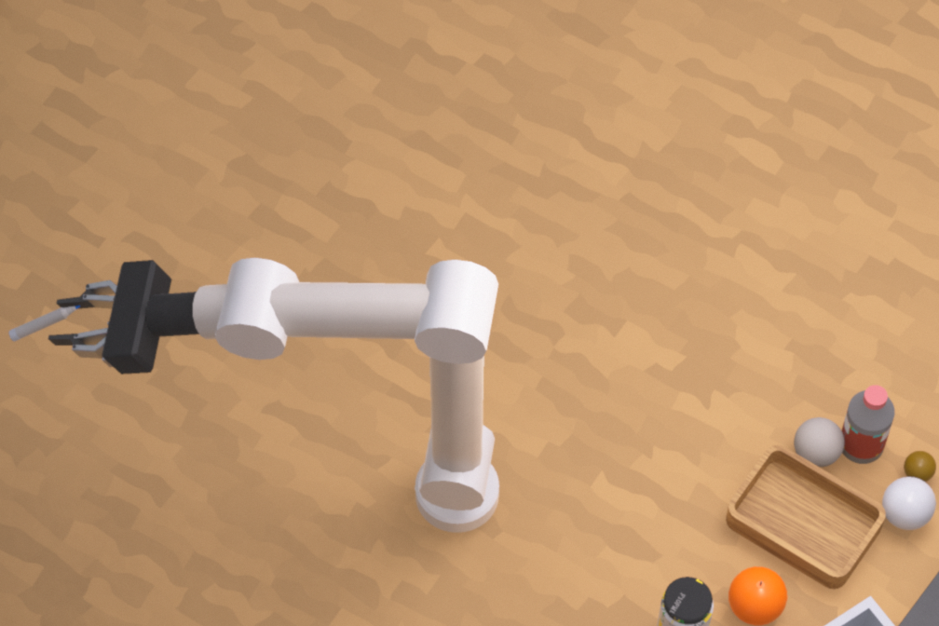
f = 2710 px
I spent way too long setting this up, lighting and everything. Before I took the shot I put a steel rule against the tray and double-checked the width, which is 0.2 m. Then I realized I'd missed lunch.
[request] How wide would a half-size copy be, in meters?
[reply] 0.1 m
